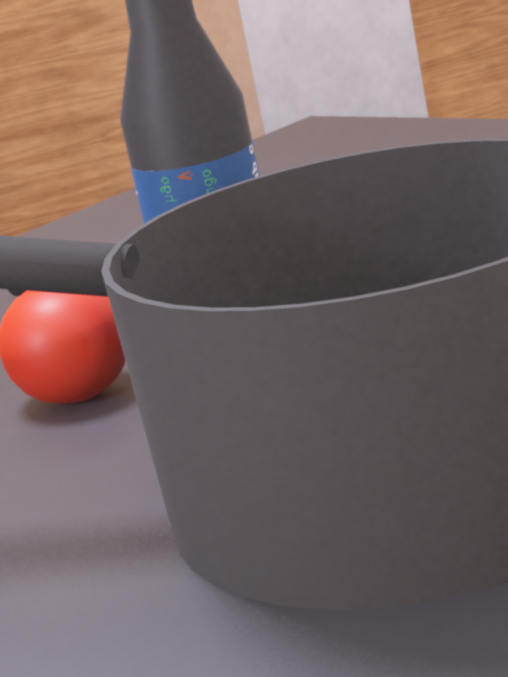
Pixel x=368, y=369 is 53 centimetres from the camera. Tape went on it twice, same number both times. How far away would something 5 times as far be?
265 centimetres
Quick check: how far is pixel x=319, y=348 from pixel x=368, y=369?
1.8 centimetres
